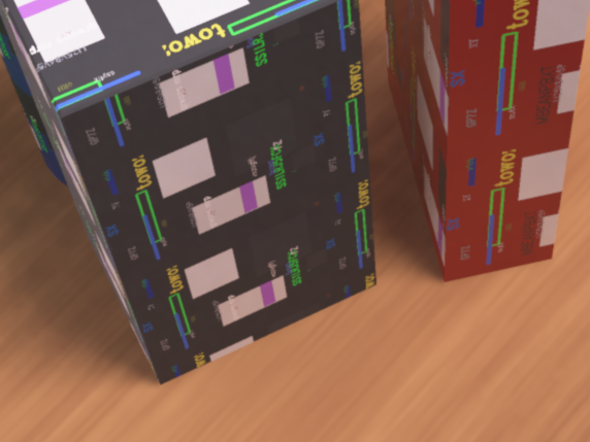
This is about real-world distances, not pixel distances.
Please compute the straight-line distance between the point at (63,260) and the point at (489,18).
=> 0.221 m
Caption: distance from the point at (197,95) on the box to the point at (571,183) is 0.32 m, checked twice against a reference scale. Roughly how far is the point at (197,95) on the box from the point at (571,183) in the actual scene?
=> 0.32 m
